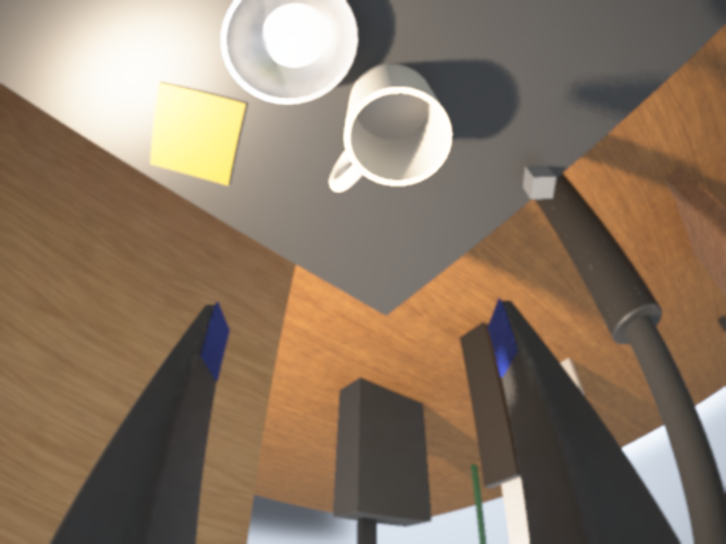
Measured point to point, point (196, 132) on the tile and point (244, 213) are 3.7 inches apart.
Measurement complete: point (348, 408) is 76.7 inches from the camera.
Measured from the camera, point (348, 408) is 76.7 inches away.
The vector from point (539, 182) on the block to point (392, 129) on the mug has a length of 5.5 inches.
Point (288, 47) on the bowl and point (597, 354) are 91.4 inches apart.
